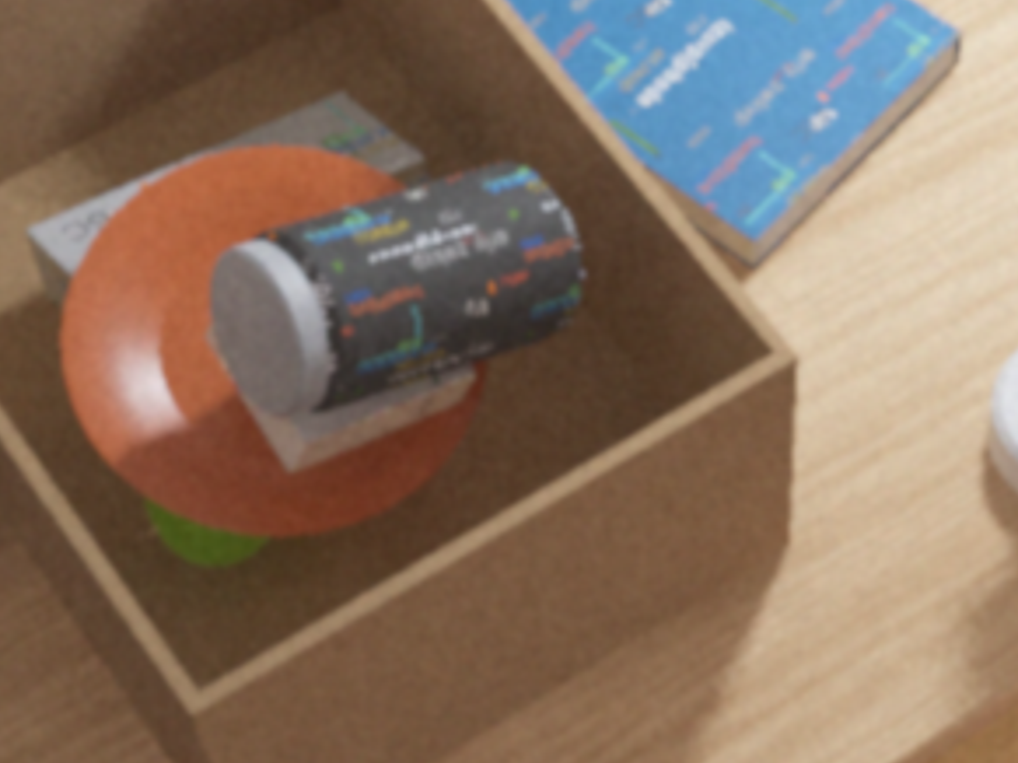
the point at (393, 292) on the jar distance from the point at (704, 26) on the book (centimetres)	35
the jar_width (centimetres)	8
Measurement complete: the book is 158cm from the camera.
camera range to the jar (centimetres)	130
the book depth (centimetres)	158
